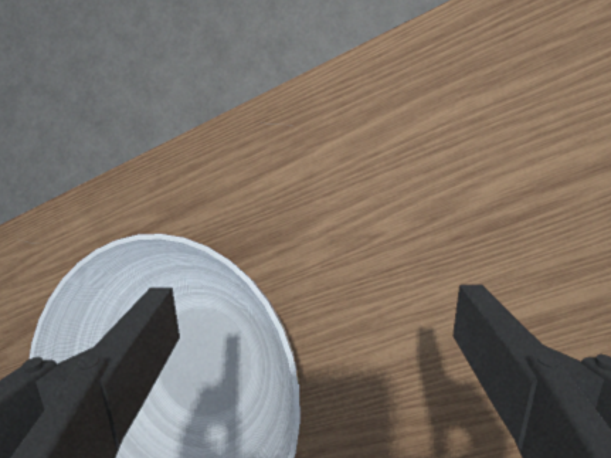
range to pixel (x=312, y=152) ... 267mm
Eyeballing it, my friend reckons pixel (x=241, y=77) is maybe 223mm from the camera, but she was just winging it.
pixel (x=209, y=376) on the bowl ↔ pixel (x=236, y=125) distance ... 192mm
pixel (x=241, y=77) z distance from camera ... 955mm
